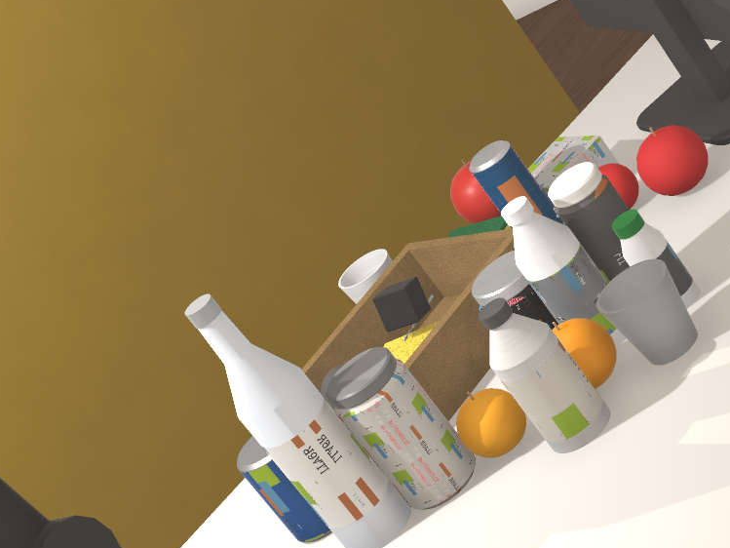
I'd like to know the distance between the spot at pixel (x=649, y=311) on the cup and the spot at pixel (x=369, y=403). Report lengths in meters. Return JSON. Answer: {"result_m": 0.28}
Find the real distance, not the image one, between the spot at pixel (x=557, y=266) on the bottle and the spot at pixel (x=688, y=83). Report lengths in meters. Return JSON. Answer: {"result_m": 0.45}
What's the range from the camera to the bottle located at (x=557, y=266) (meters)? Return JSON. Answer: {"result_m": 2.13}
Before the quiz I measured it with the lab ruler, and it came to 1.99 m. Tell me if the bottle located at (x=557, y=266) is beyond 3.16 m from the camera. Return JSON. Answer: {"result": false}
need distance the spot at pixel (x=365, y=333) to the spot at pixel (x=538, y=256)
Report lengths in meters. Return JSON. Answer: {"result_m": 0.34}
